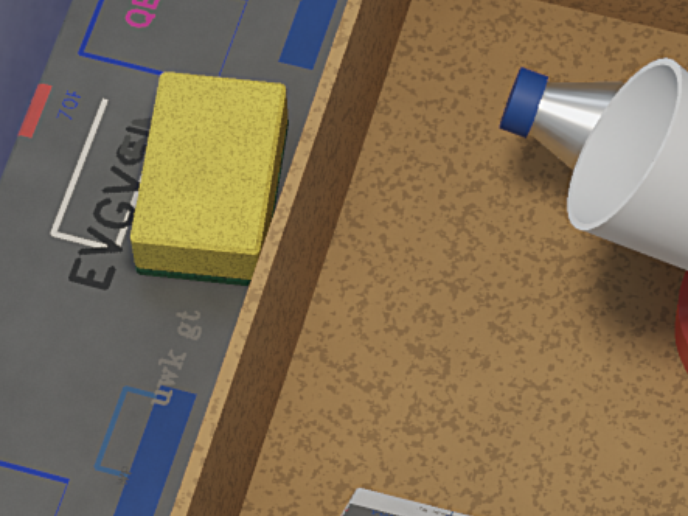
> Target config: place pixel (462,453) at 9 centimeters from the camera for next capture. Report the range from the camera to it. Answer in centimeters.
It's roughly 146 centimeters from the lens.
